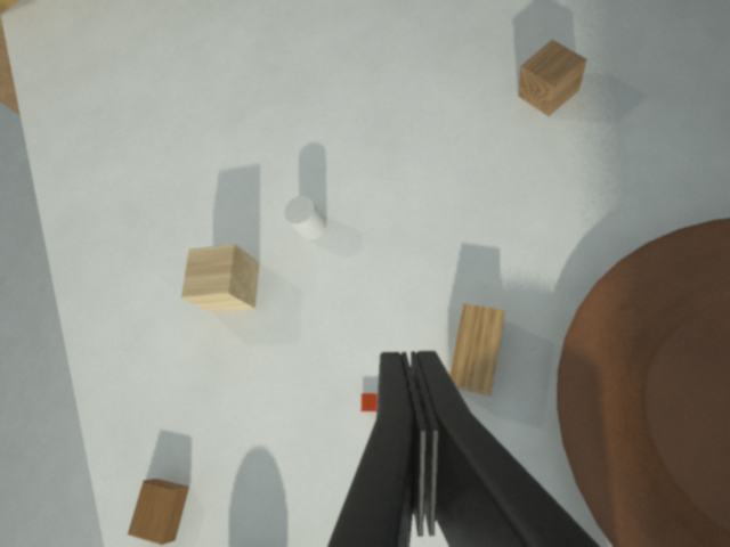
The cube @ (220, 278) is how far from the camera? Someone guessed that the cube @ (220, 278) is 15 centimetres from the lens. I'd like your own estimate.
Roughly 32.4 centimetres.

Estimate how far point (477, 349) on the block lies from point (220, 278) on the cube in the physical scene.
Looks like 19 centimetres.

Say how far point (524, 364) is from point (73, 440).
That's roughly 140.6 centimetres.

